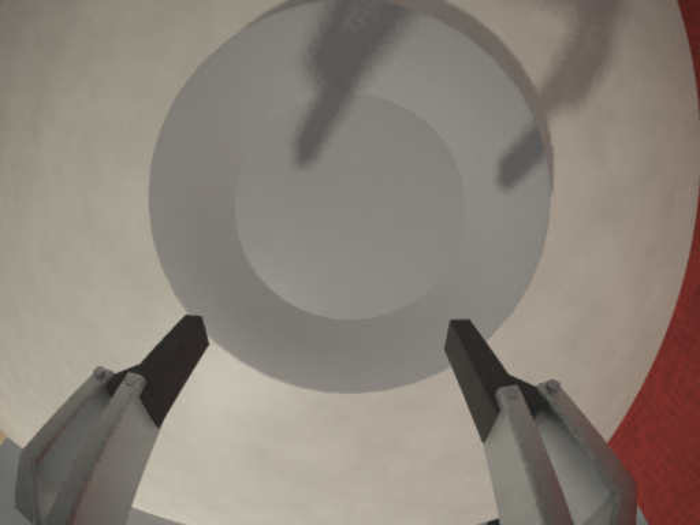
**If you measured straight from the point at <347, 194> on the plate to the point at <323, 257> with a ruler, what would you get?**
0.038 meters

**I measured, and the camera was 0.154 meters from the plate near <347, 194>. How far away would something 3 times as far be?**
0.462 meters

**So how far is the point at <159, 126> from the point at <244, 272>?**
0.106 meters

